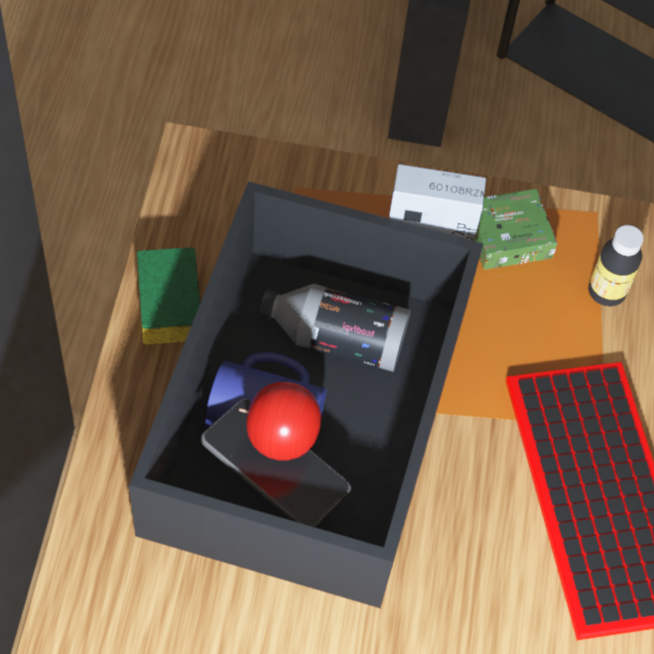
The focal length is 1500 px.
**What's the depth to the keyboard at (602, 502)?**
1.56 m

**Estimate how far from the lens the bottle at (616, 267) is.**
1.64 m

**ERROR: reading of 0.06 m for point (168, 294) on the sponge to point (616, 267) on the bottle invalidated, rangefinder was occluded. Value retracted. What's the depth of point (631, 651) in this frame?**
1.49 m

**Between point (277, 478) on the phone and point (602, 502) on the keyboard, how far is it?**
0.34 m

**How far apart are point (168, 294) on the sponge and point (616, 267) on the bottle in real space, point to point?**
0.49 m

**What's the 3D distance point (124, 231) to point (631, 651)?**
1.54 m

